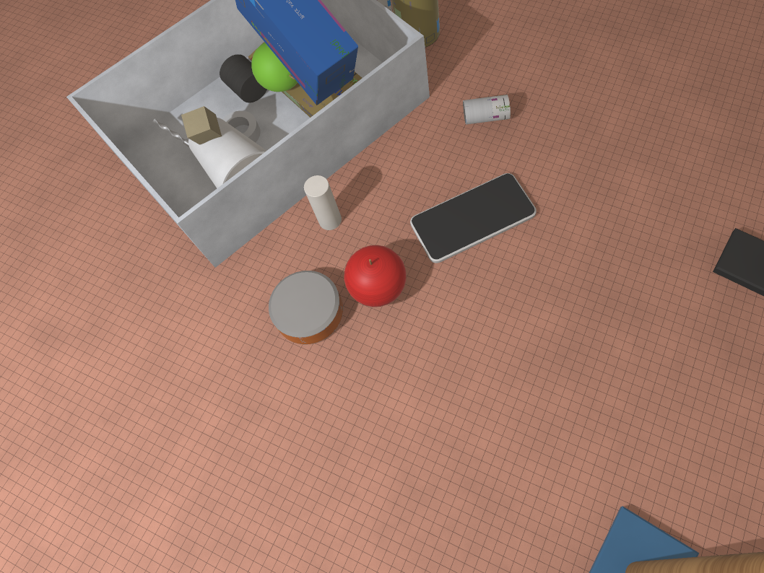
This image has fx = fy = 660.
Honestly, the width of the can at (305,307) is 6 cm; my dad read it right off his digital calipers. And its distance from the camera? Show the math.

True size = 6.0 cm (your figure)
Edge pixels: (275, 326), (336, 289)
Size in the image = √((336 - 275)² + (326 - 289)²) = 71 px
Depth = focal length × true size / size in the image = 660 × 6.0 / 71 = 55.8 cm
